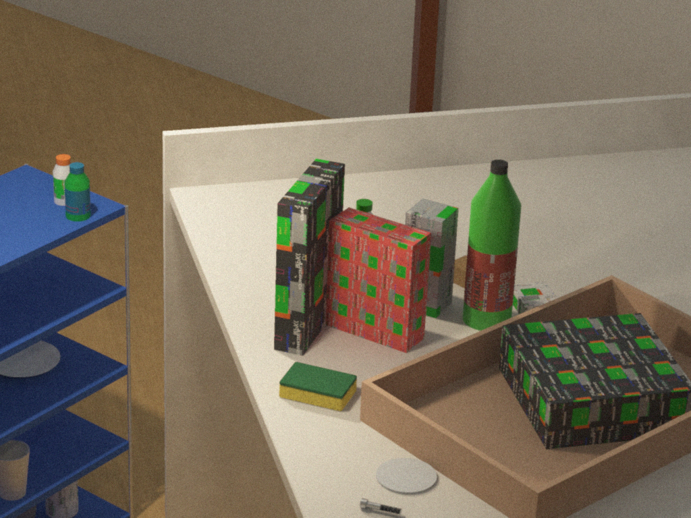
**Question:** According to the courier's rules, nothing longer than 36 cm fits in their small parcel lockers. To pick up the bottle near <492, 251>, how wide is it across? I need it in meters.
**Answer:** 0.09 meters

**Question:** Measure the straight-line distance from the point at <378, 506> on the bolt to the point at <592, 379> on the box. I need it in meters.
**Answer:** 0.44 meters

